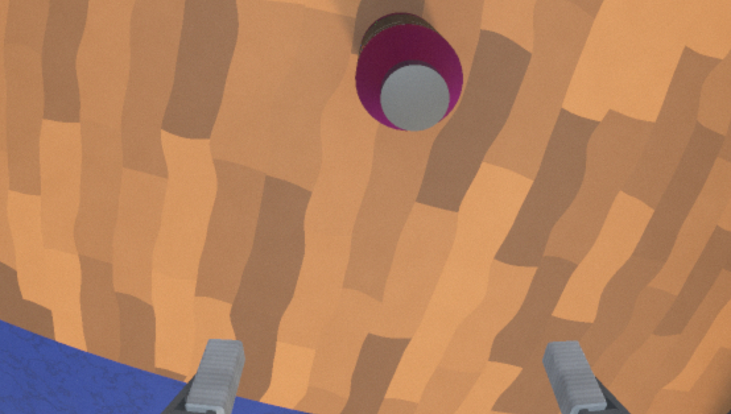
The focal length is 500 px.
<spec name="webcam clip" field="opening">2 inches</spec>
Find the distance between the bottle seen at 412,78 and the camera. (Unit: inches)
8.3 inches
